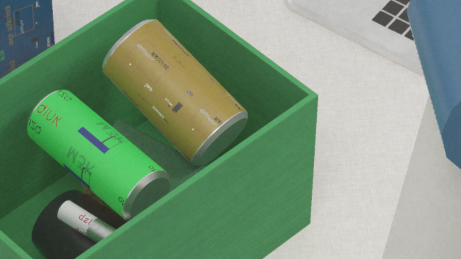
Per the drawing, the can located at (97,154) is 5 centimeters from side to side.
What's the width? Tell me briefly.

5 centimeters

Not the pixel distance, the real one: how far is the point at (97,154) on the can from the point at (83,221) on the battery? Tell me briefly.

It comes to 6 centimeters.

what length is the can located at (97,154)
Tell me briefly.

13 centimeters.

